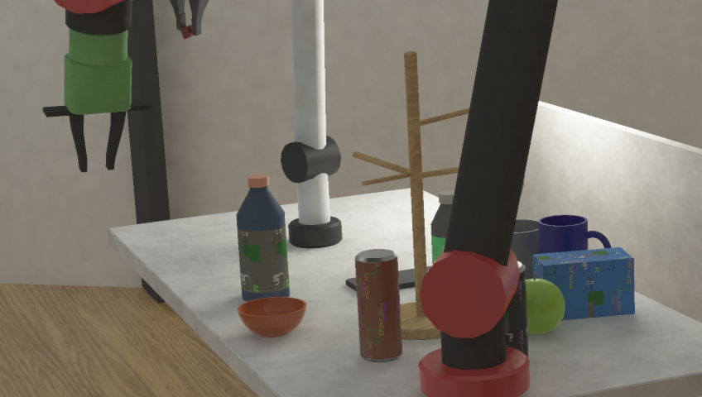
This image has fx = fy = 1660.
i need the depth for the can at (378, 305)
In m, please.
2.04 meters
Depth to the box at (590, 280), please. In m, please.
2.18 meters
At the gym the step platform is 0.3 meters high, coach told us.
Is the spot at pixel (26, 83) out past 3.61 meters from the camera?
Yes
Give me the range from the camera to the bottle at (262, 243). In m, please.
2.33 meters
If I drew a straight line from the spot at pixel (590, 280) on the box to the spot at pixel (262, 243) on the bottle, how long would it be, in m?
0.47 meters
